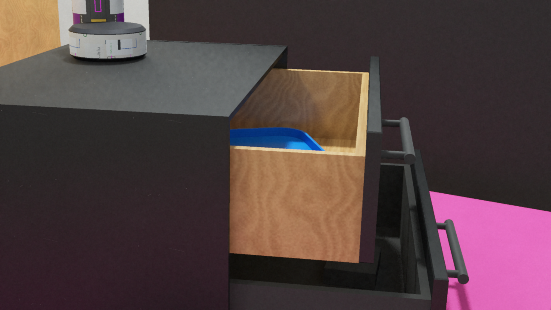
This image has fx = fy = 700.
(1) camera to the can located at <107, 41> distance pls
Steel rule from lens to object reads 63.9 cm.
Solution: 63.9 cm
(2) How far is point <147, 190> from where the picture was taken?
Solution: 48.2 cm
